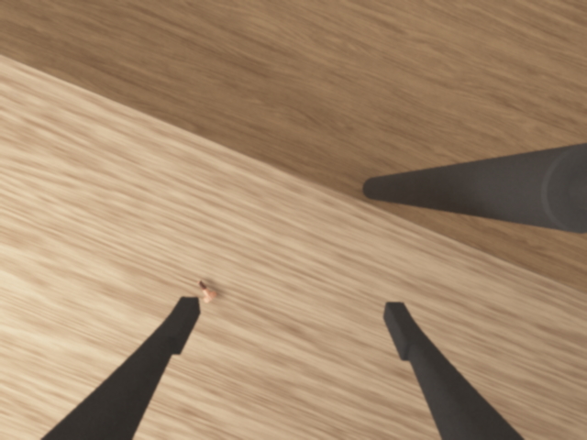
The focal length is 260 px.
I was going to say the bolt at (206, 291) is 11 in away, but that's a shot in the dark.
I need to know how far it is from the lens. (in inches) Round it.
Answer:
The bolt at (206, 291) sits about 12 in away.
